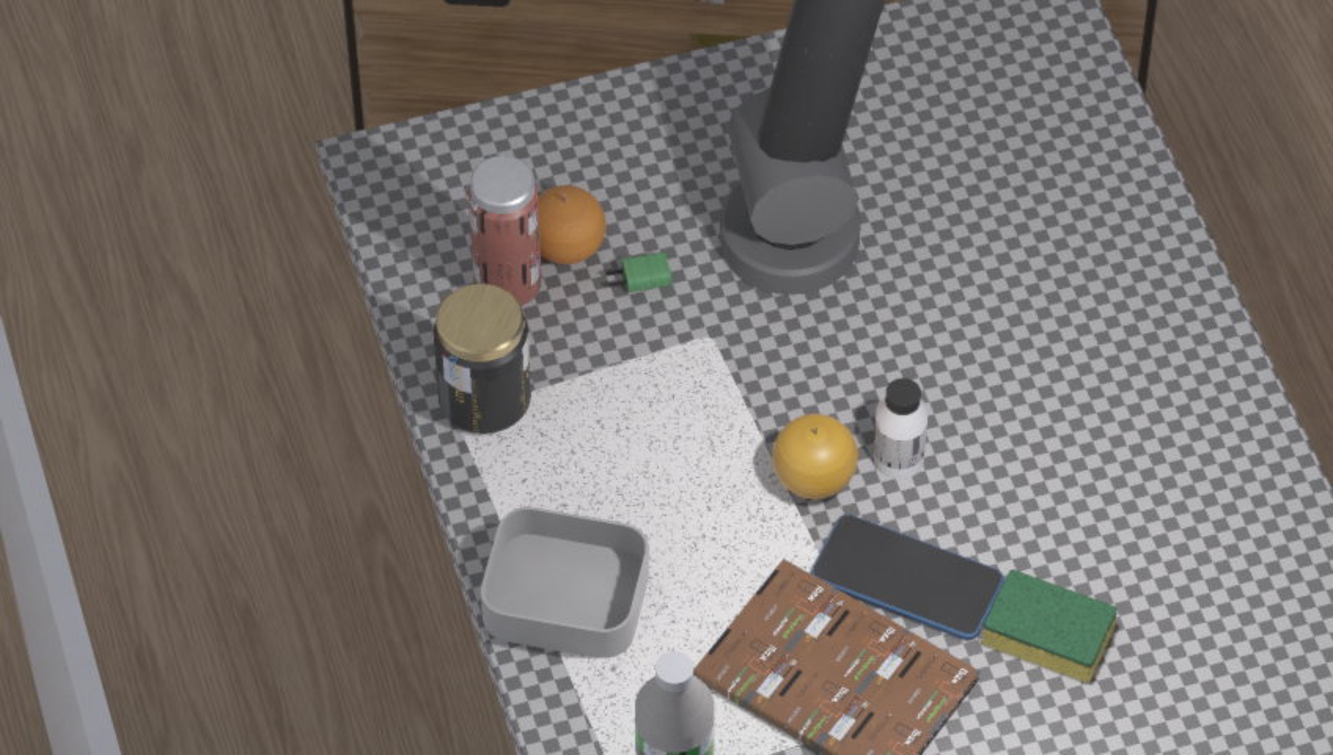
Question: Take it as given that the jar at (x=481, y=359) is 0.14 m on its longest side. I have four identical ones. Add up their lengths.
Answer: 0.56 m

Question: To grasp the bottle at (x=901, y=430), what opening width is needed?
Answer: 0.04 m

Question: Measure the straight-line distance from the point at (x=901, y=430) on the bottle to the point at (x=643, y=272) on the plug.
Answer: 0.32 m

